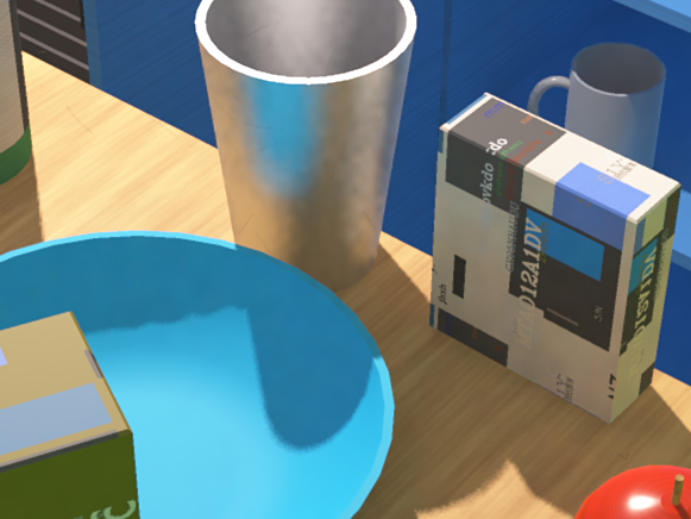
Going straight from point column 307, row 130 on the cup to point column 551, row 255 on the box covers 9.1 cm.
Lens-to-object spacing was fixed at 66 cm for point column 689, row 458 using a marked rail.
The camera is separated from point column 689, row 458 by 66 cm.
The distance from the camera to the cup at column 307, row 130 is 66 cm.
